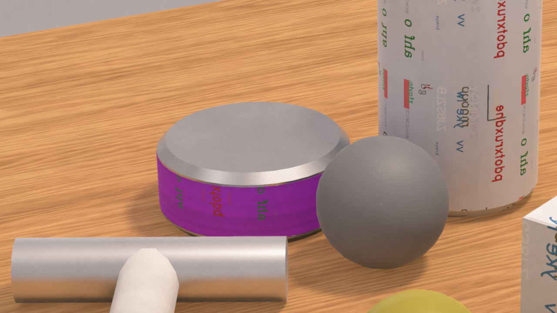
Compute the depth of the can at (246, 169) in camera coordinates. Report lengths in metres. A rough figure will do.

0.85

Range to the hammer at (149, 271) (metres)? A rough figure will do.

0.79

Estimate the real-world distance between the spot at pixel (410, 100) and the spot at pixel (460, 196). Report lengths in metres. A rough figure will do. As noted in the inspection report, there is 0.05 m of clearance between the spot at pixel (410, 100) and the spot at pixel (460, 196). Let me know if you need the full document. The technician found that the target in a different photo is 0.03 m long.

0.05

